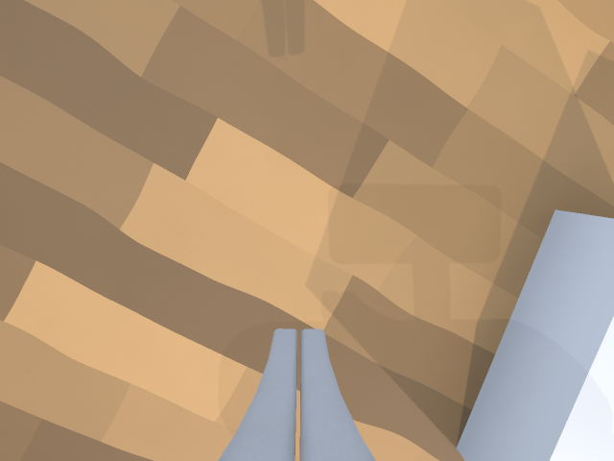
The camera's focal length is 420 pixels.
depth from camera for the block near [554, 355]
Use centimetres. 17 cm
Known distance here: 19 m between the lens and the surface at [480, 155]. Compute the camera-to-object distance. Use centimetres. That 19 m doesn't fit this picture. I'd estimate 18.6 cm.
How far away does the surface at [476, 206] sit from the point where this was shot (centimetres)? 19 cm
